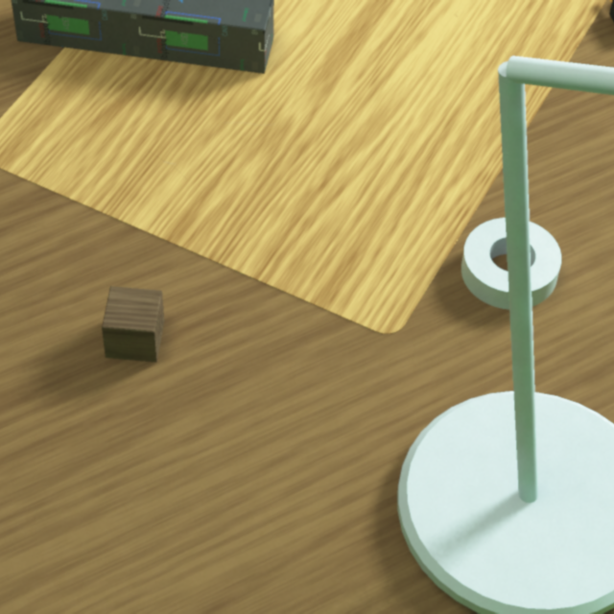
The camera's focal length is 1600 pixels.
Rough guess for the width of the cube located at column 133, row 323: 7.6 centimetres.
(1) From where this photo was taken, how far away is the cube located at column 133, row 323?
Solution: About 104 centimetres
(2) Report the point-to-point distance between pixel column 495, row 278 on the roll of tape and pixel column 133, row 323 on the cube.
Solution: About 24.9 centimetres
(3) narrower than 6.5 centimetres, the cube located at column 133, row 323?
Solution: Yes
